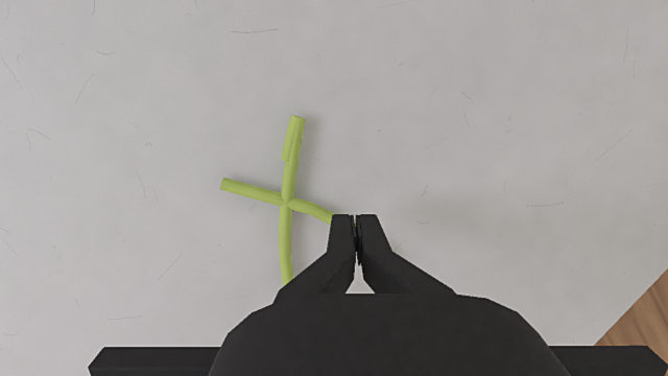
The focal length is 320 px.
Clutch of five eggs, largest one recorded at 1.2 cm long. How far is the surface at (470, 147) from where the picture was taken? 16.2 cm
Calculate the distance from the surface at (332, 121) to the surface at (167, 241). 10.7 cm
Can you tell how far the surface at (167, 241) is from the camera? 17.1 cm
